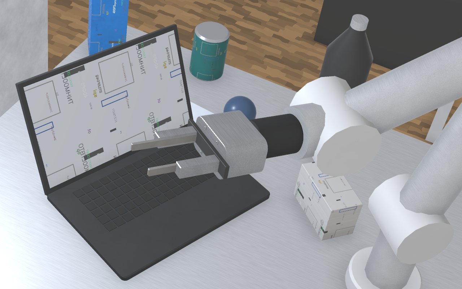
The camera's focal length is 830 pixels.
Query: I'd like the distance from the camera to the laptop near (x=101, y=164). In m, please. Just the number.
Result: 1.52
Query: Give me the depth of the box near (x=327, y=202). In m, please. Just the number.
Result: 1.45
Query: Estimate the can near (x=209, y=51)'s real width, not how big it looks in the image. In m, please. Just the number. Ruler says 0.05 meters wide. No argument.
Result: 0.05
